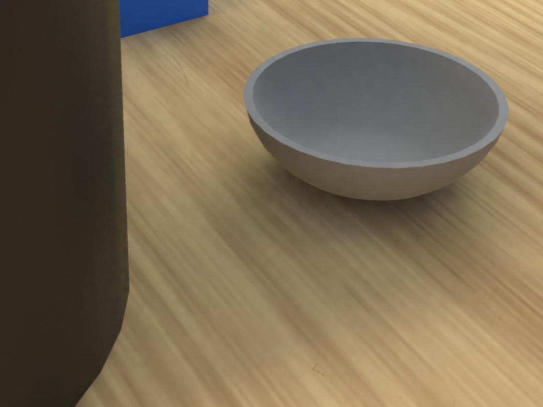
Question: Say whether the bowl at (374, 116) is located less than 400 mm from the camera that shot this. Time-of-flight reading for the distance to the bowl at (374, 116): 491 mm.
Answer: No

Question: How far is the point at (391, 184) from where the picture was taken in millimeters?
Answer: About 409 mm

